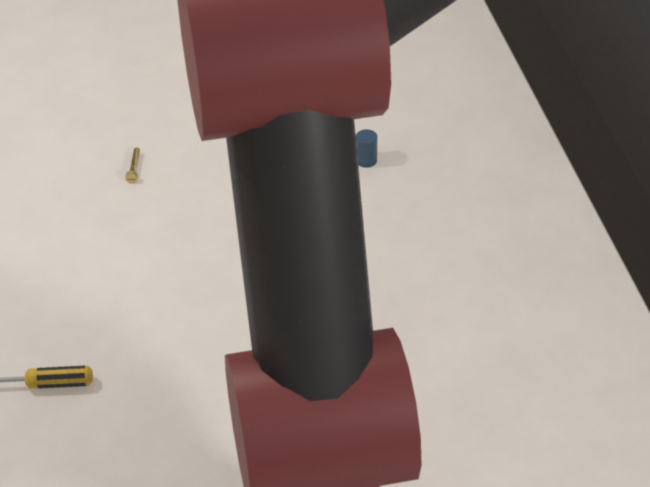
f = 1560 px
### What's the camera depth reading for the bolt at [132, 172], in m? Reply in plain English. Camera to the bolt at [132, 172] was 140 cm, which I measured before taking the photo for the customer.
In camera coordinates, the bolt at [132, 172] has a depth of 1.4 m.

